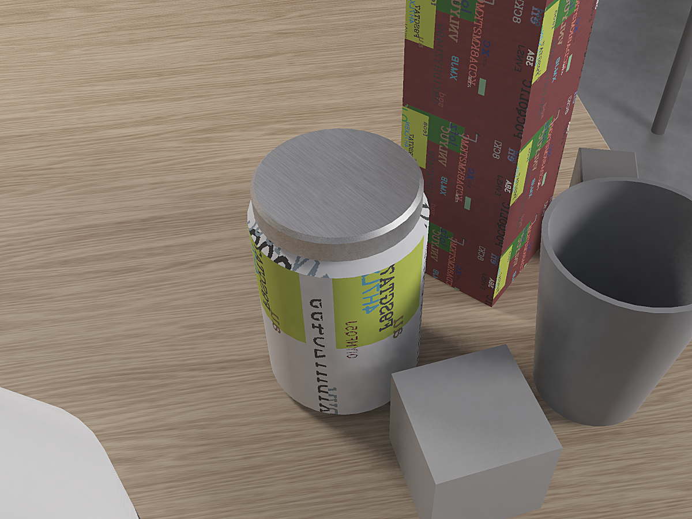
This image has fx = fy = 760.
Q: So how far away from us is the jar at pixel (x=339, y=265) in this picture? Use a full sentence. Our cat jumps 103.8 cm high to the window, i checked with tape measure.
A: The depth of the jar at pixel (x=339, y=265) is 33.4 cm.
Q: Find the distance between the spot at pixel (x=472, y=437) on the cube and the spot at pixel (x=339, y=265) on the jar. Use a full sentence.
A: From the spot at pixel (x=472, y=437) on the cube to the spot at pixel (x=339, y=265) on the jar it is 9.9 cm.
